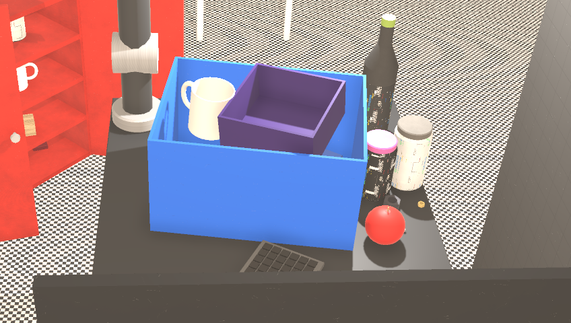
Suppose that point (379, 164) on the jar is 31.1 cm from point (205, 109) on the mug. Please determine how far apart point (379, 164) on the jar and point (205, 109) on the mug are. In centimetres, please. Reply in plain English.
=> Straight line: 31.1 cm.
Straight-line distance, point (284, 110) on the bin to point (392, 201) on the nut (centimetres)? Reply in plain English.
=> 25 cm
